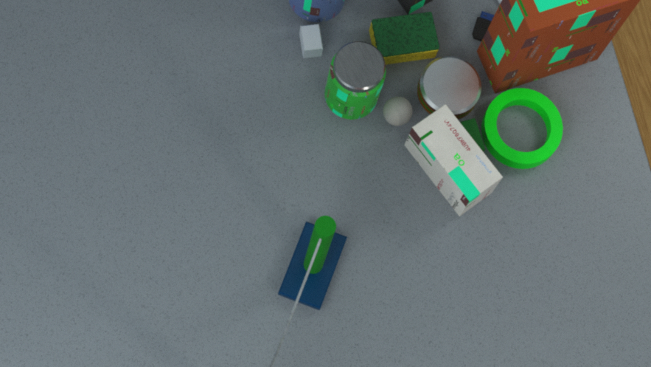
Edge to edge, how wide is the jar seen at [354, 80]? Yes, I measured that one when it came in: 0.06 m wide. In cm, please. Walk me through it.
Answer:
Actual size ≈ 6.0 cm (given)
Answer: 6.0 cm
